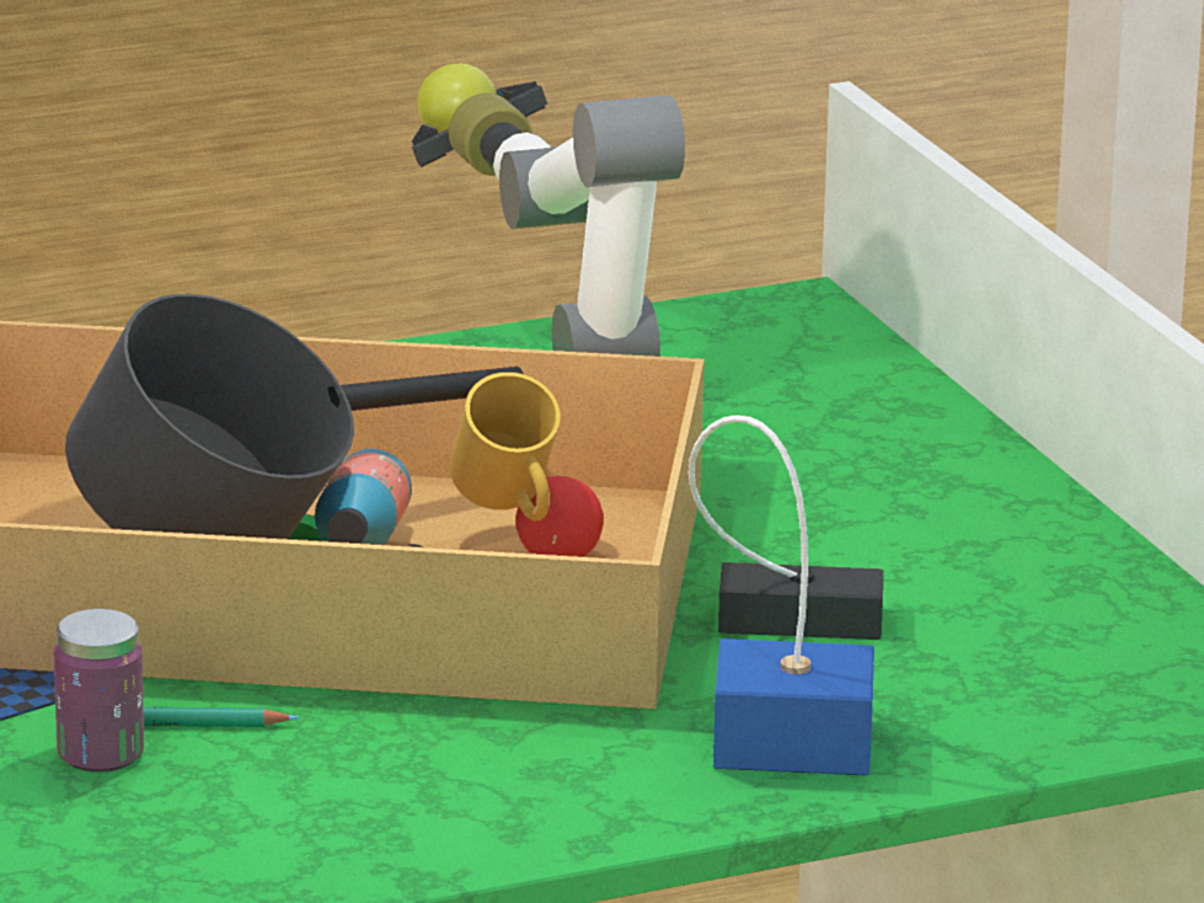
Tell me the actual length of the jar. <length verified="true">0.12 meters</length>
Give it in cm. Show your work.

Actual size ≈ 12.0 cm, as given
Answer: 12.0 cm
